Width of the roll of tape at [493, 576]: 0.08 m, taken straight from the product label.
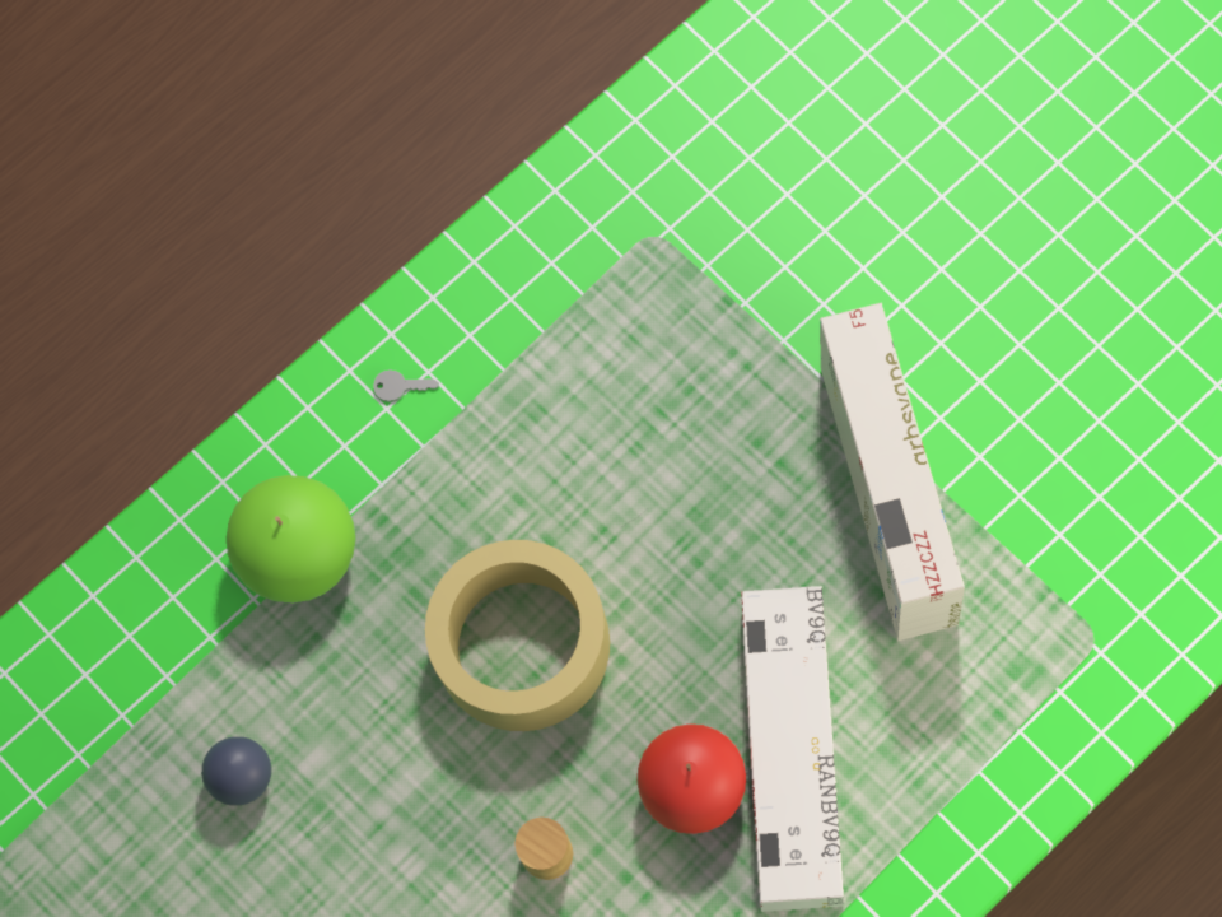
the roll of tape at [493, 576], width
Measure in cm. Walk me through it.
Actual size = 8.0 cm (given)
There's nothing to calculate: the width is 8.0 cm.
